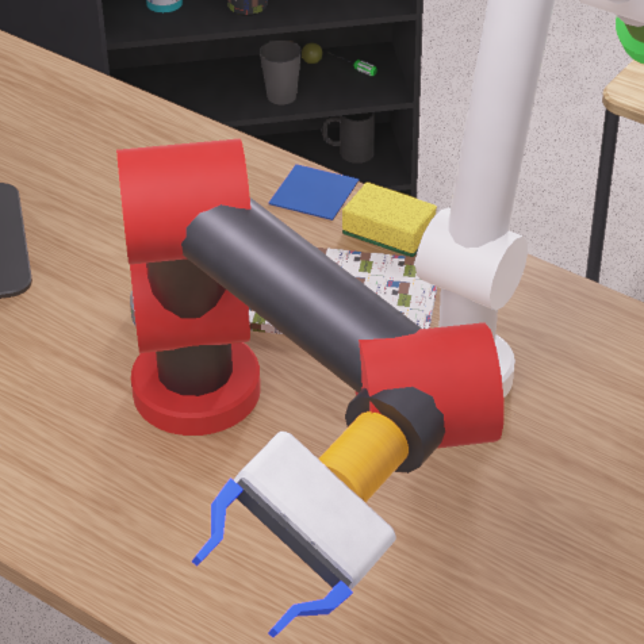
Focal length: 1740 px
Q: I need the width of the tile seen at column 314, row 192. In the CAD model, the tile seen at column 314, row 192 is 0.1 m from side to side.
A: 0.1 m wide.
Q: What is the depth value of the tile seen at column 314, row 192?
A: The depth is 2.5 m.
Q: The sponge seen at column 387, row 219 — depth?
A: It's 2.4 m away.
